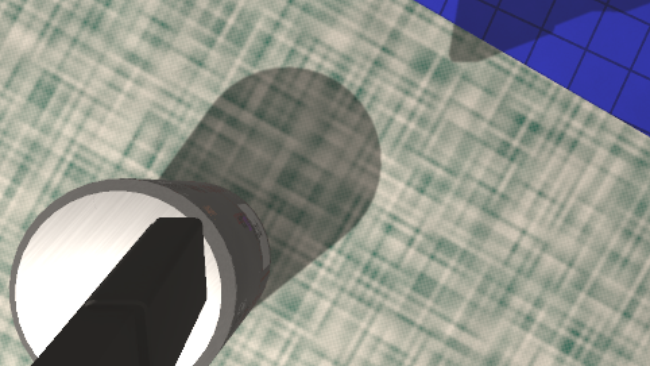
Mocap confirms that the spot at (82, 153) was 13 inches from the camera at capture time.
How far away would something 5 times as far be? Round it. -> 65 inches
